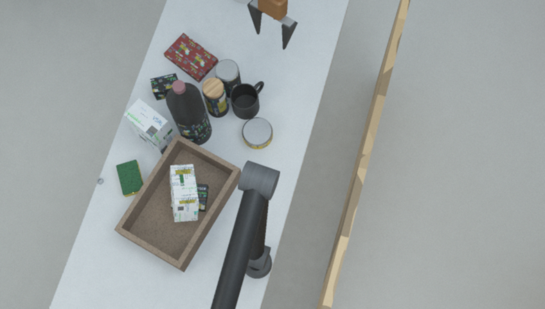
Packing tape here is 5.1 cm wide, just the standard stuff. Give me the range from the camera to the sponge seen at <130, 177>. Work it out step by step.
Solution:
Actual span ≈ 6.0 cm
Opposite edges: (119, 181), (141, 175)
Span in the image = sqrt((141 - 119)^2 + (181 - 175)^2) = 23 px
Focal length ≈ 670 px
Distance = focal length * actual span / span in the image = 670 * 6.0 / 23 = 174.8 cm
